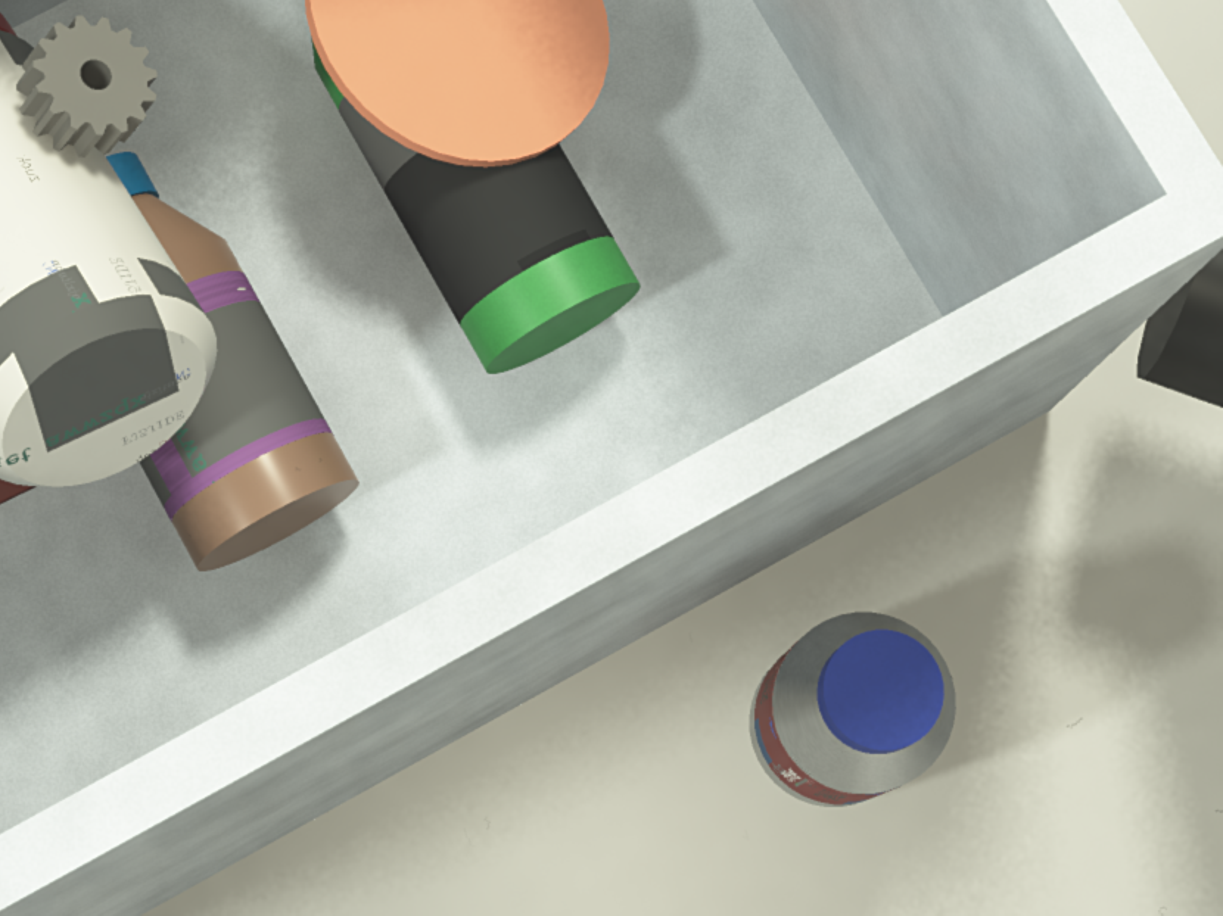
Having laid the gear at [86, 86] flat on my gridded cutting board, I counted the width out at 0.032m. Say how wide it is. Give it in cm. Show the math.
Actual size: about 3.2 cm (from the question)
No estimate is needed, so the answer is 3.2 cm.
